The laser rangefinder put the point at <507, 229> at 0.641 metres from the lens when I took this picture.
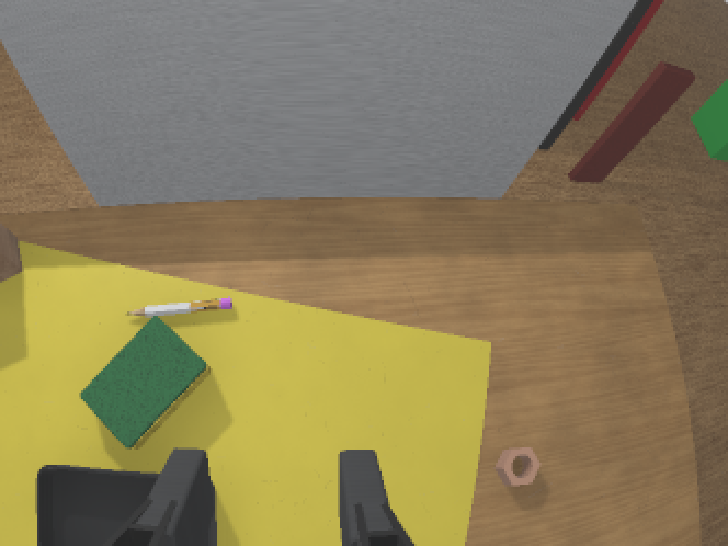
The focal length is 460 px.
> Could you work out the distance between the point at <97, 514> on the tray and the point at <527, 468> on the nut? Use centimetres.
approximately 50.6 cm
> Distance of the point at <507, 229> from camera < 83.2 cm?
yes
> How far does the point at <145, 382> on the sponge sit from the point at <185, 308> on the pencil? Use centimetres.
approximately 10.4 cm
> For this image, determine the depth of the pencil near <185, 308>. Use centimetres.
approximately 51.2 cm
